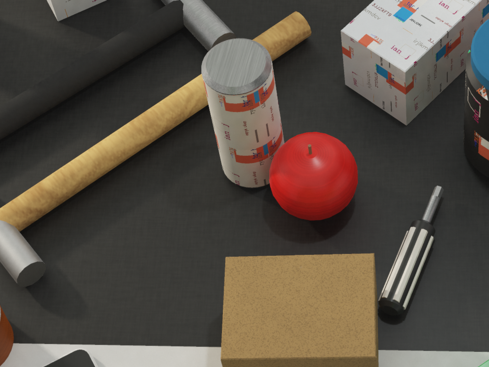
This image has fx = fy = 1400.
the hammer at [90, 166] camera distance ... 1143 mm
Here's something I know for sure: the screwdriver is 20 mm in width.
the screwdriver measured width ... 20 mm
